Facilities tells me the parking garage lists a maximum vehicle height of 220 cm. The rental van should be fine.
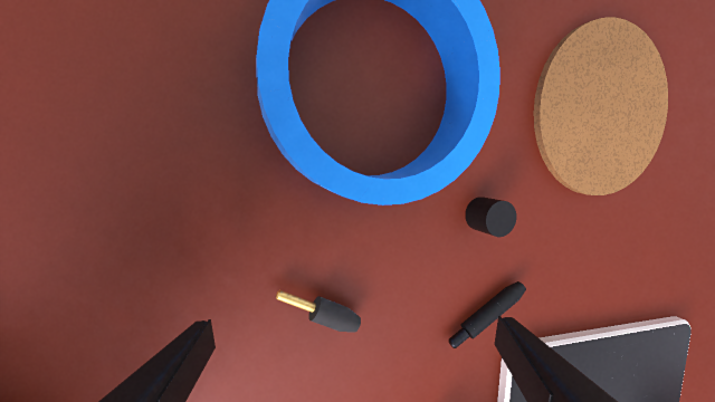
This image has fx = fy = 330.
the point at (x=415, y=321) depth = 16.6 cm.
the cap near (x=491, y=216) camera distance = 15.2 cm.
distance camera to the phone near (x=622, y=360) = 20.5 cm.
